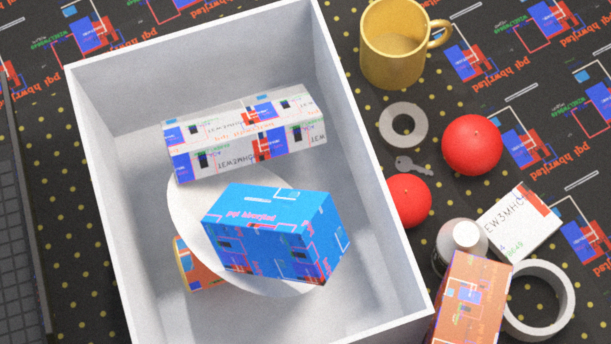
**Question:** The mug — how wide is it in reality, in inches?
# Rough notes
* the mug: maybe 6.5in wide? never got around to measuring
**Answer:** 4.1

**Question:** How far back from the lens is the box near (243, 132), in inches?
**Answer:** 42.2

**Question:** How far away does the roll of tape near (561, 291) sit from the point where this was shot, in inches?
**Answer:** 45.6

